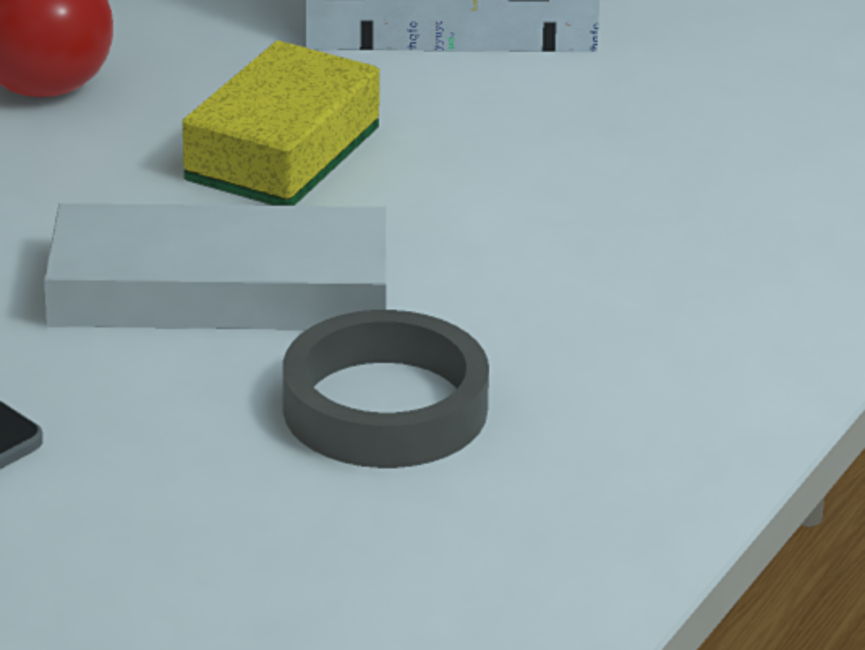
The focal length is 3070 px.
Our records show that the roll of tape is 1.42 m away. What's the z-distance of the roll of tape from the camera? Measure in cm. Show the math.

Distance from the camera = 142.0 cm (from the question)
Answer: 142.0 cm
